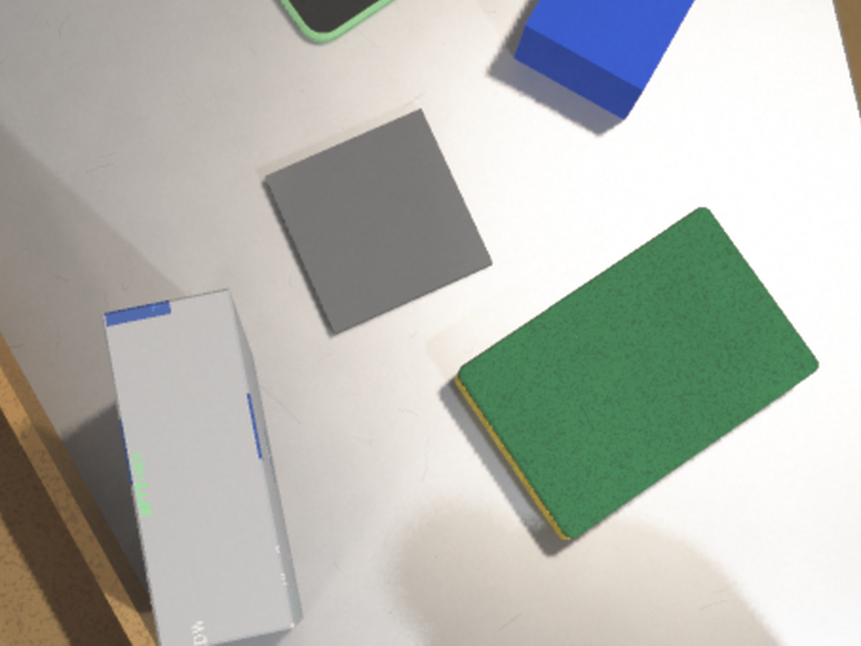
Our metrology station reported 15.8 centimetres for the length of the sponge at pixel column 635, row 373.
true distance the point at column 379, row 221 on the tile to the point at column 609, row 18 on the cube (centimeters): 16.2
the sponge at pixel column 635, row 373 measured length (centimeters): 15.8
